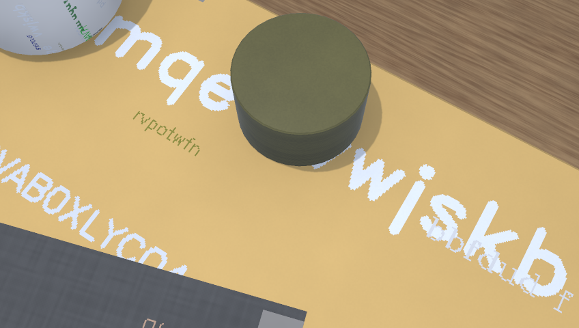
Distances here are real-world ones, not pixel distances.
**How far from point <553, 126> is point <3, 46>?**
approx. 106.2 cm

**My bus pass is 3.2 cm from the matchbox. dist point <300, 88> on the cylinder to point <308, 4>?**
approx. 105 cm

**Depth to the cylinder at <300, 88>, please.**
approx. 23.8 cm

